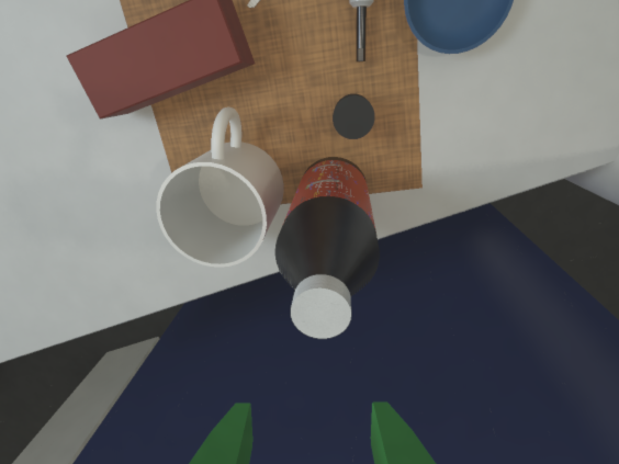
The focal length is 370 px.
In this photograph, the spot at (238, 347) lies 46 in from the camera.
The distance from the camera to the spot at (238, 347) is 46 in.
